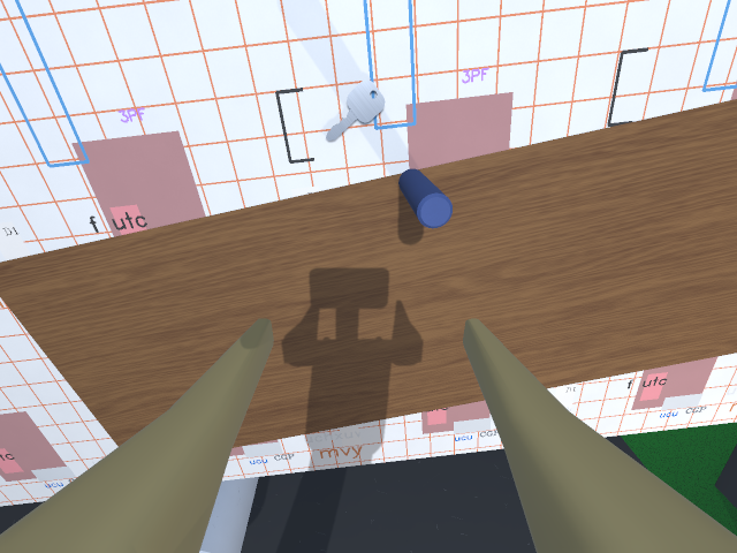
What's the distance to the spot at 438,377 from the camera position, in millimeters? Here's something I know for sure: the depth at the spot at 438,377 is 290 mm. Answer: 290 mm
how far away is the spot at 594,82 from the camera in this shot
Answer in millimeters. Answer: about 199 mm
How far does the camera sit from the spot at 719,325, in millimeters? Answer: about 281 mm
